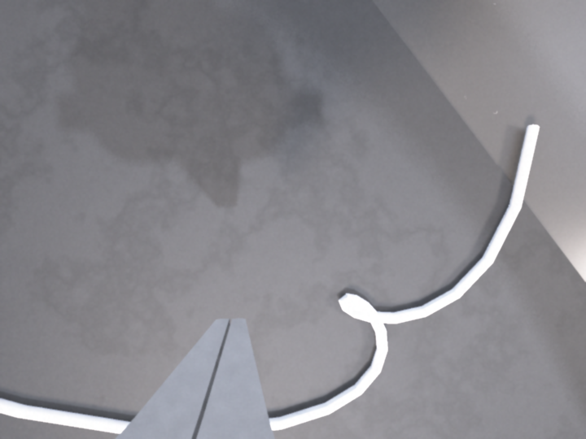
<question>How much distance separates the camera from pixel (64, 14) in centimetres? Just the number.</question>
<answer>18.4</answer>
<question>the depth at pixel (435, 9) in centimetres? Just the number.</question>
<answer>19.8</answer>
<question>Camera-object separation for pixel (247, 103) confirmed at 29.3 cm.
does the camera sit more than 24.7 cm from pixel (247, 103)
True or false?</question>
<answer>true</answer>
